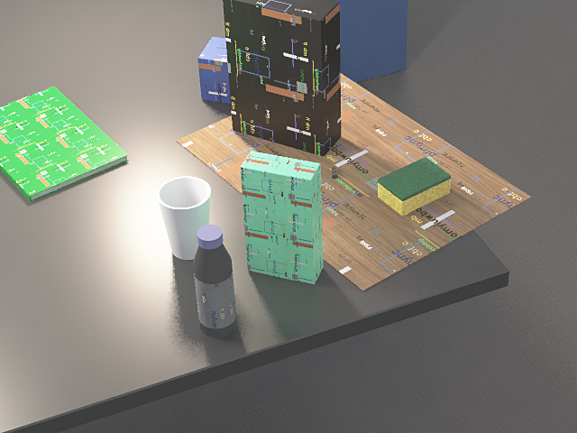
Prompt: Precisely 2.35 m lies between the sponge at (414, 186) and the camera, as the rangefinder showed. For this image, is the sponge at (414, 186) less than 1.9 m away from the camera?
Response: No.

